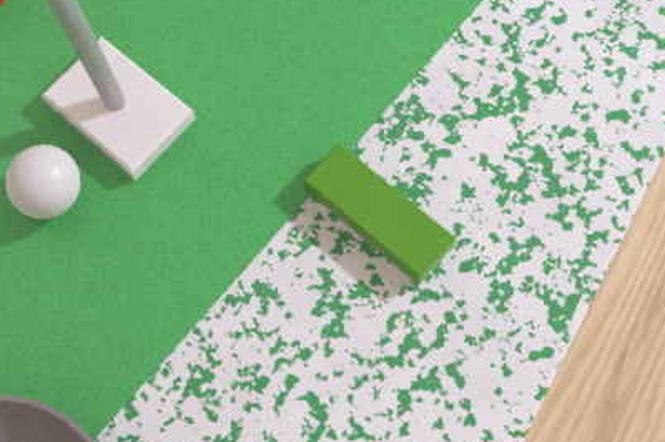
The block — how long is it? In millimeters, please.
roughly 84 mm
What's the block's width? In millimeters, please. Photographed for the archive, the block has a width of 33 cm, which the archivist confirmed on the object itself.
33 cm can't be right. It looks like about 33 mm.
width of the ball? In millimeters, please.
roughly 41 mm
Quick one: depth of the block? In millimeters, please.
roughly 557 mm
